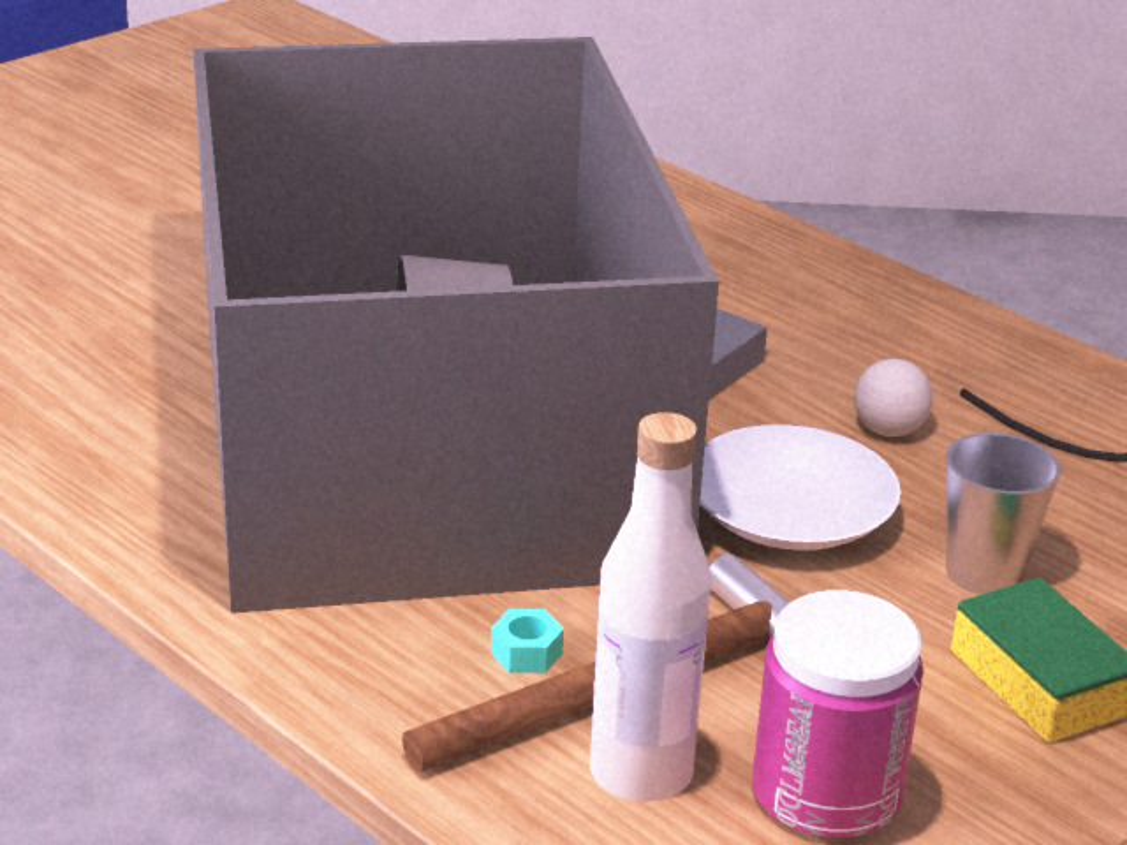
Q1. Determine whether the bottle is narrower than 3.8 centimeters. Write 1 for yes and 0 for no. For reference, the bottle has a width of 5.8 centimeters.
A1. 0

